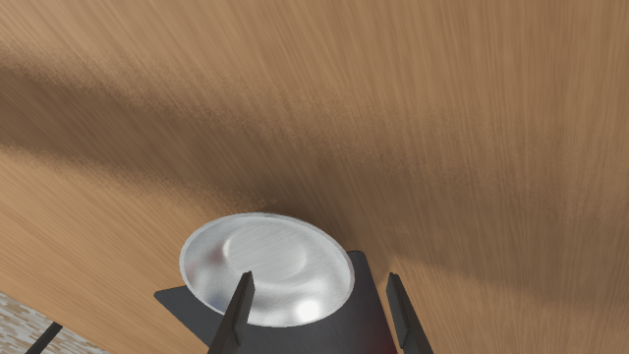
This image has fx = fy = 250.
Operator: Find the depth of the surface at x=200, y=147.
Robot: The depth is 155 mm.
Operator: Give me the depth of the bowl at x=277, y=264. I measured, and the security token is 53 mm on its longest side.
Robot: The camera is 202 mm from the bowl at x=277, y=264.
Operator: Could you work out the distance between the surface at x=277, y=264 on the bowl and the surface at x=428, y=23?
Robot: It comes to 186 mm.
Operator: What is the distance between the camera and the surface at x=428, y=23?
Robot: That's 118 mm.
